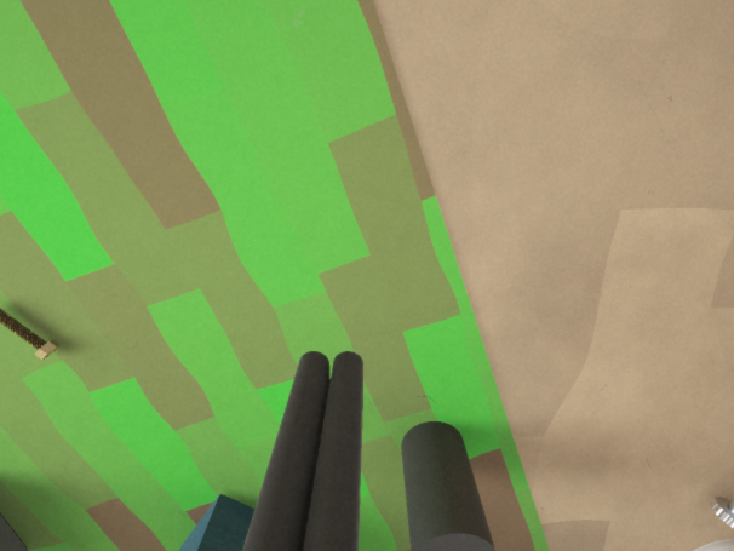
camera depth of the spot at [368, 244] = 135 mm
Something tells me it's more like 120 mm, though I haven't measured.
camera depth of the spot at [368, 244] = 135 mm
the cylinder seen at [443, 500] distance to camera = 129 mm
